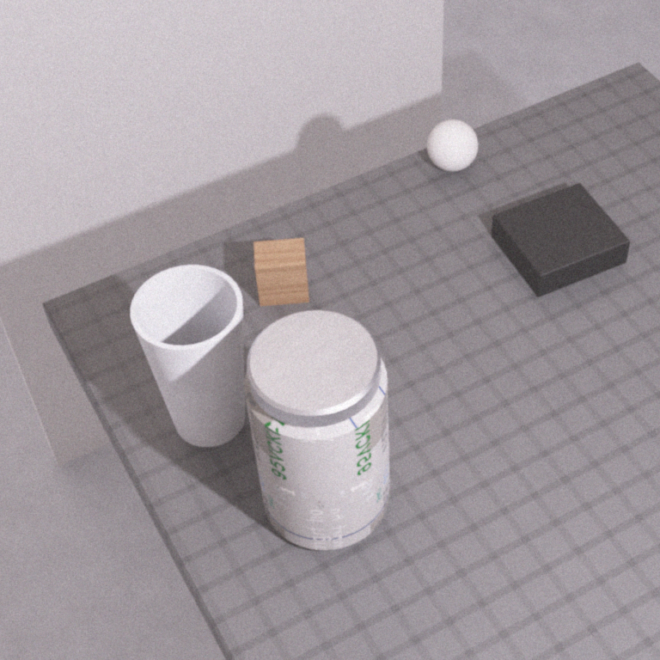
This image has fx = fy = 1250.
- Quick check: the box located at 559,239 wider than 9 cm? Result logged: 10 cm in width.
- Yes.
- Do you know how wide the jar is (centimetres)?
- 10 cm.
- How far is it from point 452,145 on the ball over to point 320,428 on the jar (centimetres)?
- 44 cm.
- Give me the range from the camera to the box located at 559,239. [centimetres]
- 112 cm.
